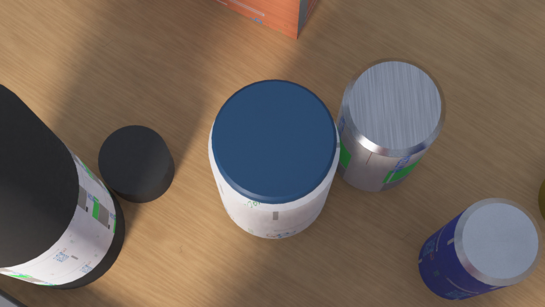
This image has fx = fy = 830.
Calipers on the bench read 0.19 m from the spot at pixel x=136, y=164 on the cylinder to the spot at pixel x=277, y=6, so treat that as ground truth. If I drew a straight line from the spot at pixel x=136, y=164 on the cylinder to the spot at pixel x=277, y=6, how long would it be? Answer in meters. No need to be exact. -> 0.19 m
